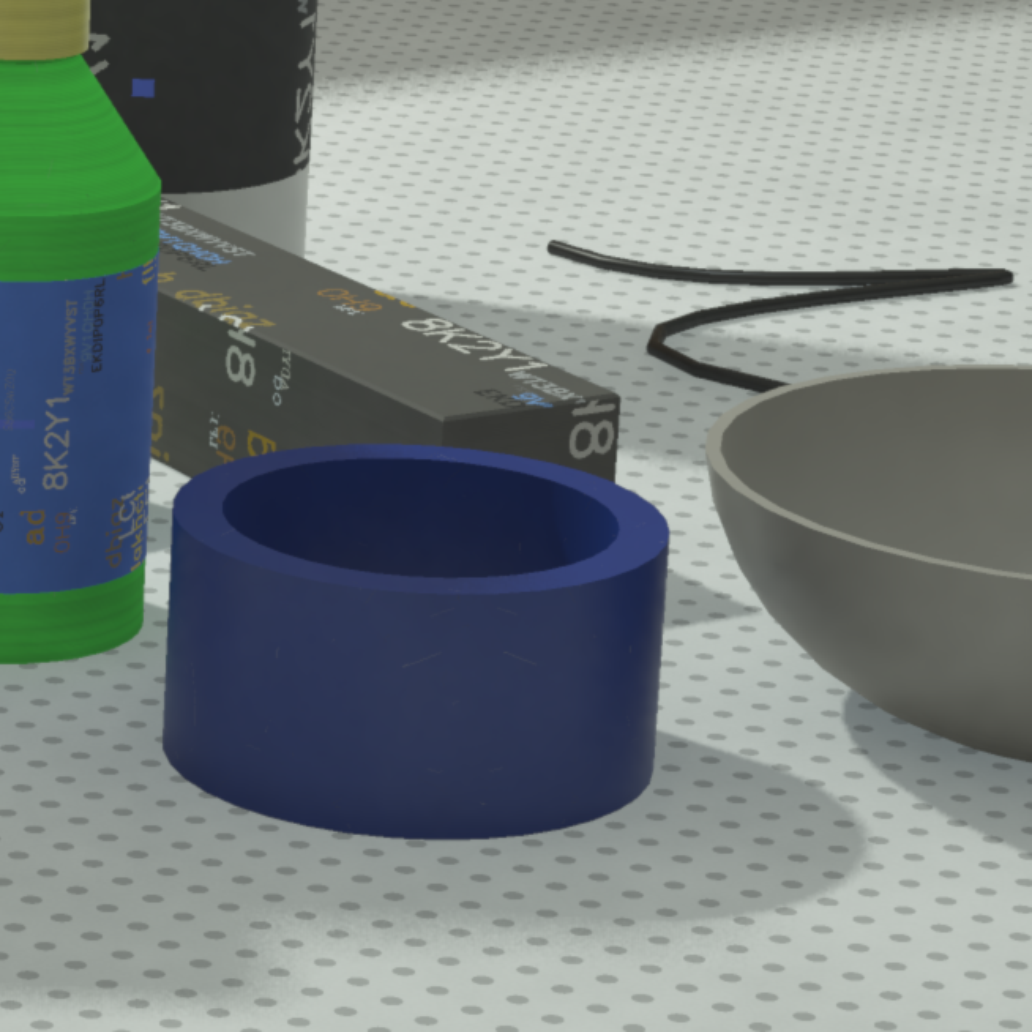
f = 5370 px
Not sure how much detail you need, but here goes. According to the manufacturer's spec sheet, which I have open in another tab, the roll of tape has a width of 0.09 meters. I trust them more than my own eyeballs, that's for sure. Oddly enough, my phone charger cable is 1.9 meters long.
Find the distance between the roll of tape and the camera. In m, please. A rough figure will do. The depth is 0.96 meters.
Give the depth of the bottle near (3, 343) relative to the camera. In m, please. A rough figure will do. 1.03 meters.
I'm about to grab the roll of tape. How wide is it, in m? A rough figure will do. I'll go with the given 0.09 meters.
